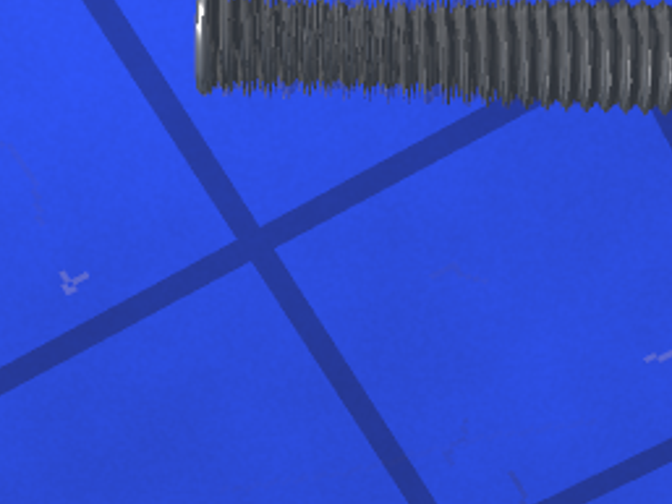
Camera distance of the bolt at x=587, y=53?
166 mm
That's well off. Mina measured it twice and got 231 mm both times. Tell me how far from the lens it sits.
231 mm
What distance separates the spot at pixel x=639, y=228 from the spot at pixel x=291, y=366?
61 mm
